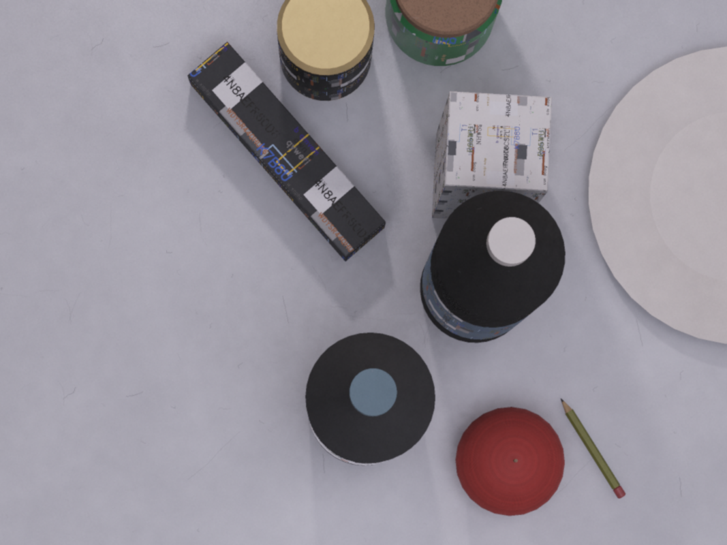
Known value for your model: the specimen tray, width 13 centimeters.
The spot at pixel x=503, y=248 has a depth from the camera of 126 centimeters.
